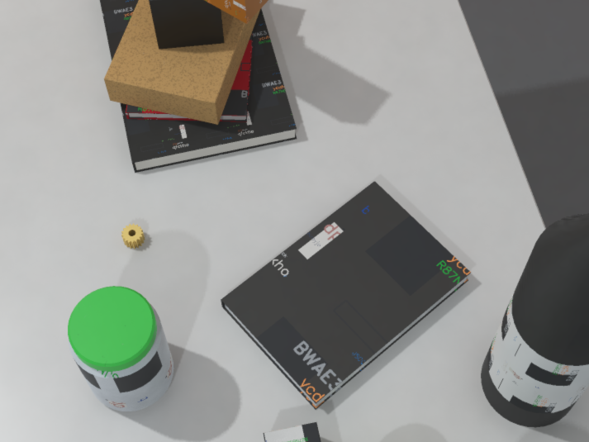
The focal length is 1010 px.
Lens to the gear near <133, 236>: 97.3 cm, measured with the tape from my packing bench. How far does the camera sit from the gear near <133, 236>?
Depth: 97.3 cm.
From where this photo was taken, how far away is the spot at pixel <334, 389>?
It's 90.4 cm away.
